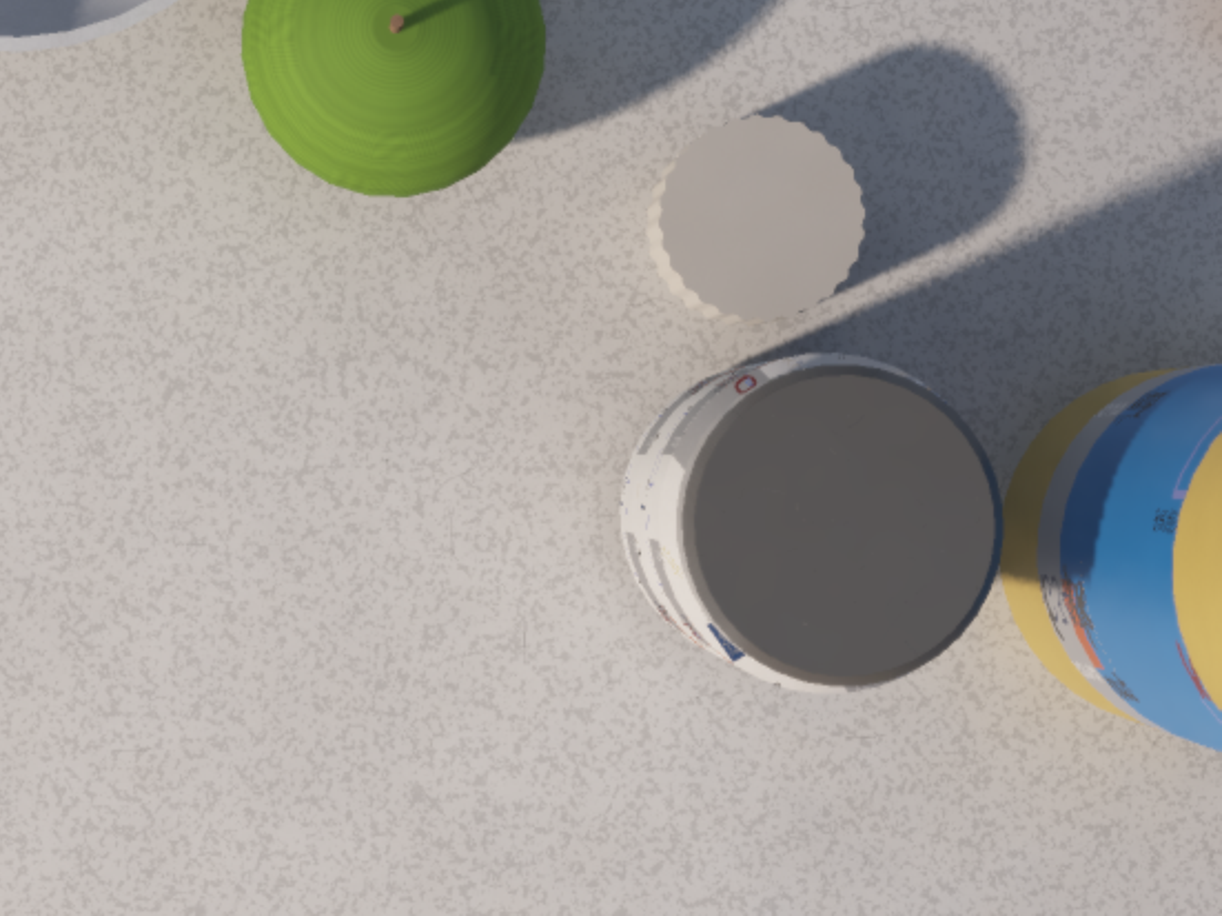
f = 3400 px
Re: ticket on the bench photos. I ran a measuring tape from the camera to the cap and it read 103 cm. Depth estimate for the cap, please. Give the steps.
Distance from the camera ≈ 103.0 cm (your figure)
There's nothing to calculate: the depth is 103.0 cm.
